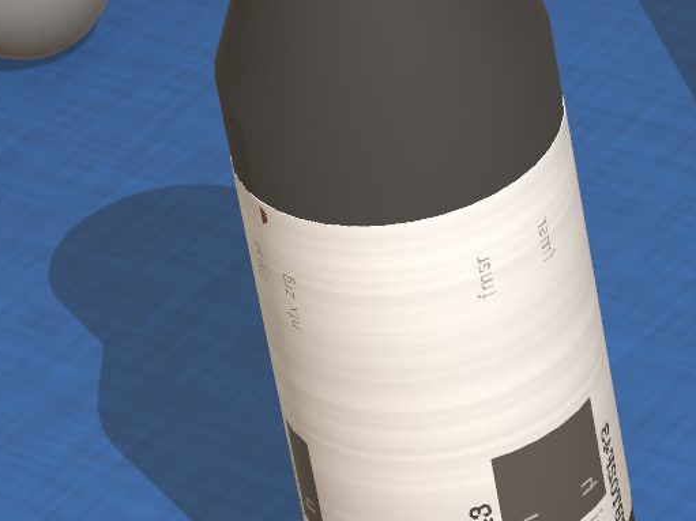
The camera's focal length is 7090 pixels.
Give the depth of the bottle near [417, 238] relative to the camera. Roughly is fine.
Depth: 100 centimeters.

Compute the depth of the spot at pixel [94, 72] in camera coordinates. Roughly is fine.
Roughly 121 centimeters from the viewpoint.

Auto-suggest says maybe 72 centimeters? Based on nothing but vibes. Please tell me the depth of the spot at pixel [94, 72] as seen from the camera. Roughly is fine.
About 121 centimeters from the camera.

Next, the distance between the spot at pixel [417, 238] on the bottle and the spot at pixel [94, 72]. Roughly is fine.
Around 21 centimeters, point to point.

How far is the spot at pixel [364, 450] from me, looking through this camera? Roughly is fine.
Roughly 103 centimeters.

